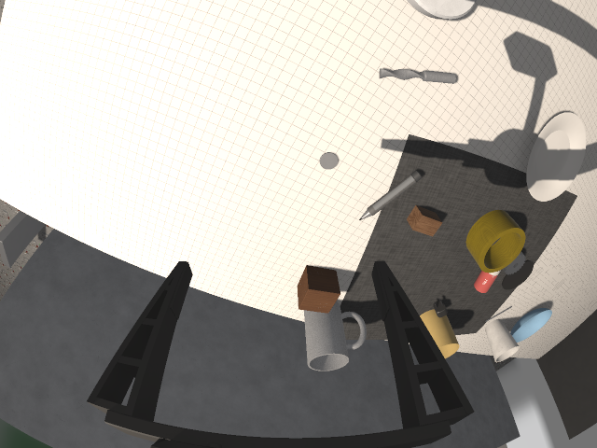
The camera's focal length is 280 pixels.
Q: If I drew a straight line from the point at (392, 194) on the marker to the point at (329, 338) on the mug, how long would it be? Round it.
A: Approximately 23 cm
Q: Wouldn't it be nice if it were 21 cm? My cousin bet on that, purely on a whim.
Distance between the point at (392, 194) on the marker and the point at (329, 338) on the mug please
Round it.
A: Approximately 23 cm
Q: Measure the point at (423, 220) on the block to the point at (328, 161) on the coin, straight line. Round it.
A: Approximately 15 cm
